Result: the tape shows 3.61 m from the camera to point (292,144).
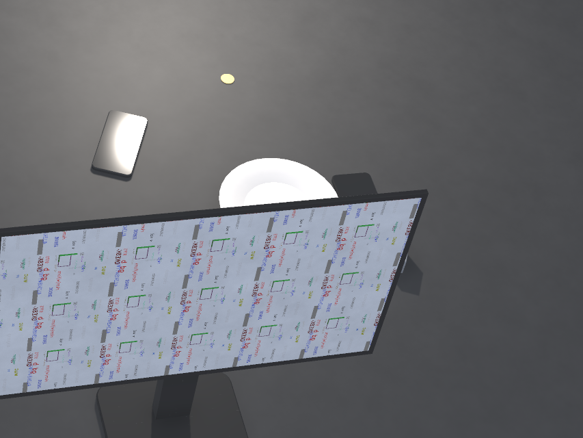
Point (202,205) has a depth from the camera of 3.45 m.
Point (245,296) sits 2.85 m from the camera.
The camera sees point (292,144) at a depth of 3.61 m.
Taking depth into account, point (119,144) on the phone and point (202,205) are 0.22 m apart.
